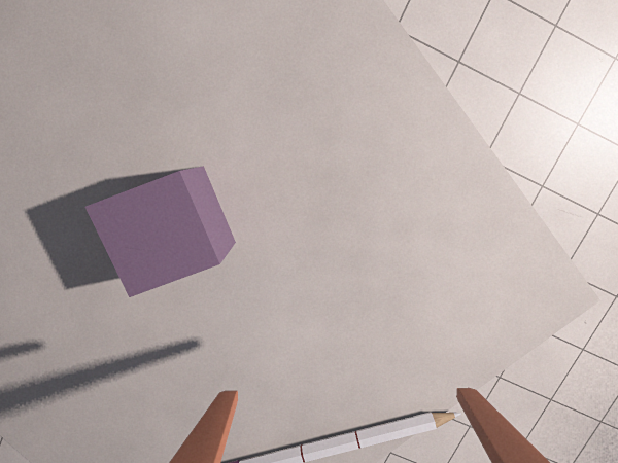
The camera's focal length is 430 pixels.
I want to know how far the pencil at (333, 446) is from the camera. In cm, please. 23.9
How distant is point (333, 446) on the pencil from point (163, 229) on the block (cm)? 15.4
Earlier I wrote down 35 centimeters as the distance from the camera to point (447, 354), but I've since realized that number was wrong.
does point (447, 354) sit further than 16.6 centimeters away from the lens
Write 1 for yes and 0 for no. 1
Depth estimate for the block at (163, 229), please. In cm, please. 17.9
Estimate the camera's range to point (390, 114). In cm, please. 21.2
